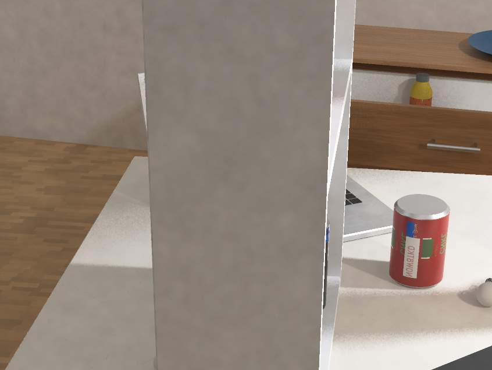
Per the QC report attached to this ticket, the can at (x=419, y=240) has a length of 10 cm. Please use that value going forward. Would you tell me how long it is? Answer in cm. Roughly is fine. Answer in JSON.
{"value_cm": 10}

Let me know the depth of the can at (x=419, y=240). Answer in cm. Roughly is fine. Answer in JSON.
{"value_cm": 99}

